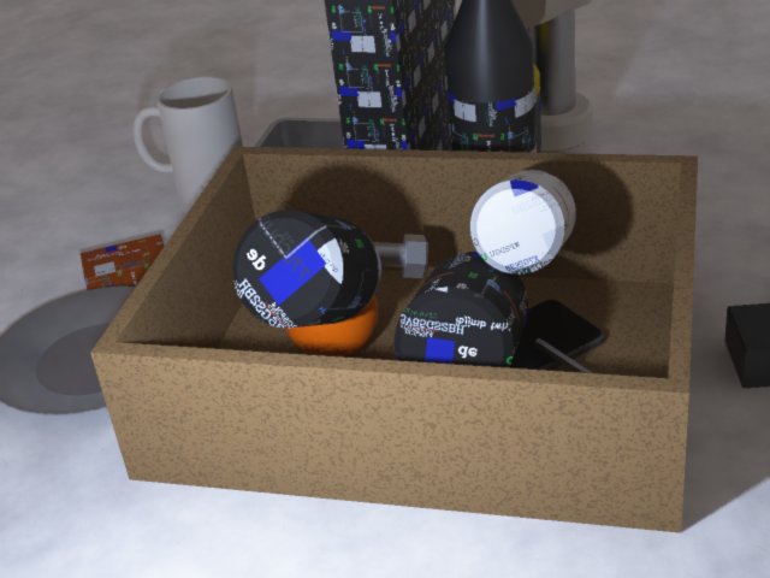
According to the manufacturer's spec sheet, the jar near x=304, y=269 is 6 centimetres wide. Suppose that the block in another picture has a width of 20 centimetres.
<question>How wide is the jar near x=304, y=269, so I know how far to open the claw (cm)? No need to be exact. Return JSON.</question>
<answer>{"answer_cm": 6}</answer>
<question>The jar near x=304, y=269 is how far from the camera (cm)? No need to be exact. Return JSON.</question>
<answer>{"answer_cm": 61}</answer>
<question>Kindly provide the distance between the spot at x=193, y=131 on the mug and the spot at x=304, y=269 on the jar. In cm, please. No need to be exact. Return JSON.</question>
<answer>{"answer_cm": 31}</answer>
